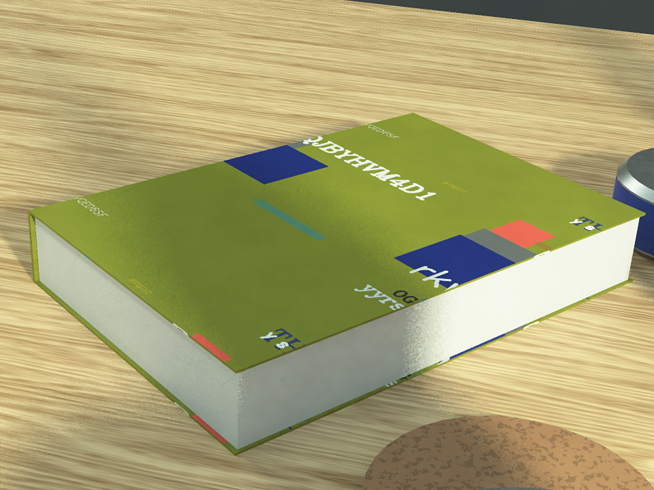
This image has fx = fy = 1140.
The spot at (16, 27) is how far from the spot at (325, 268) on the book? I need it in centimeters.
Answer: 49.1
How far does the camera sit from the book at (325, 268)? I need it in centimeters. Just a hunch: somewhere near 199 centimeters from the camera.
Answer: 45.6
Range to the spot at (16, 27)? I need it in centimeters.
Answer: 85.3
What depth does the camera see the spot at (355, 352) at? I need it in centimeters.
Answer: 42.6
